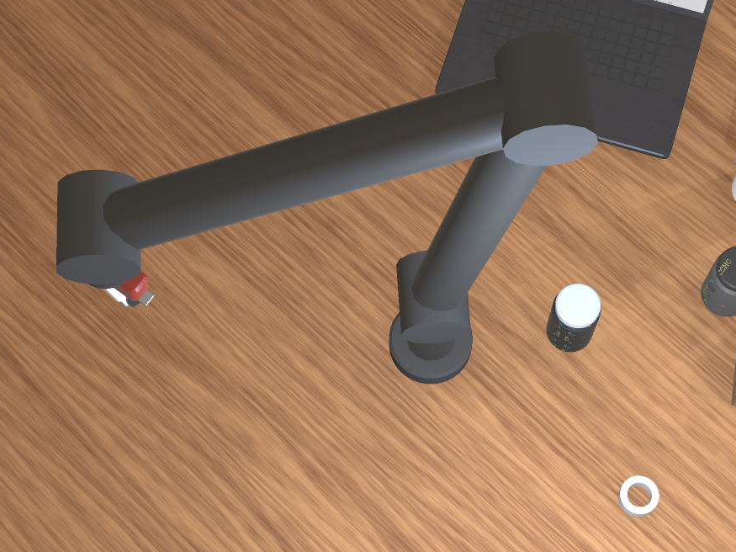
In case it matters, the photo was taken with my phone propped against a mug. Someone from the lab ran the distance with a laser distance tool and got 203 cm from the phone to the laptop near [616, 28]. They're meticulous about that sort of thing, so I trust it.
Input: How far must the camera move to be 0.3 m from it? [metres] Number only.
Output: 1.73
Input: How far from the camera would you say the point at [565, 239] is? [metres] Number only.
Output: 1.94
